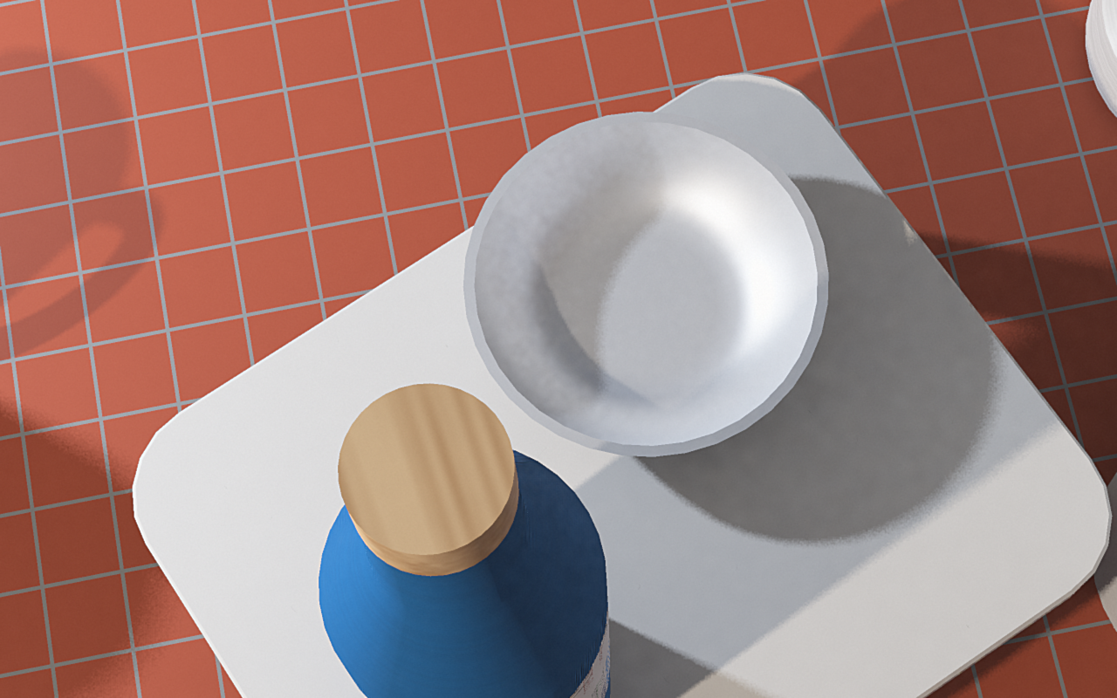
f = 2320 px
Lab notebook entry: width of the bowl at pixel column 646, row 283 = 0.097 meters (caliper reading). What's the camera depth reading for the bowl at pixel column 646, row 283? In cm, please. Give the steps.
Actual size ≈ 9.7 cm (as stated)
Opposite edges: (463, 284), (827, 284)
Apparent size = 827 - 463 = 364 px
Depth = focal length × actual size / apparent size = 2320 × 9.7 / 364 = 61.8 cm
